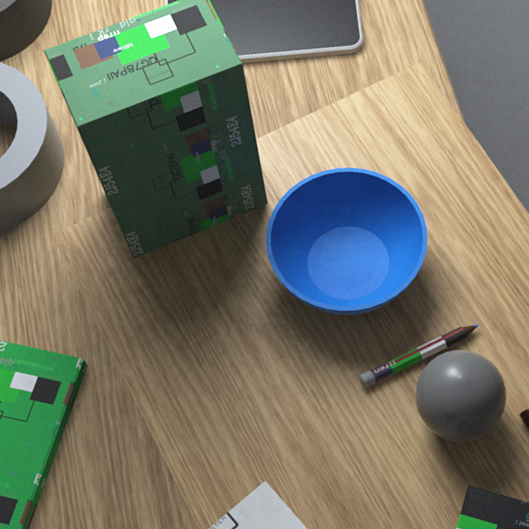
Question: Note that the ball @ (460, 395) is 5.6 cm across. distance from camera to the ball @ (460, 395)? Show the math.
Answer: Actual size = 5.6 cm (your figure)
Opposite edges: (420, 415), (501, 375)
Apparent size = sqrt((501 - 420)**2 + (415 - 375)**2) = 90 px
Focal length ~ 1160 px
Distance = focal length * actual size / apparent size = 1160 * 5.6 / 90 = 72.2 cm
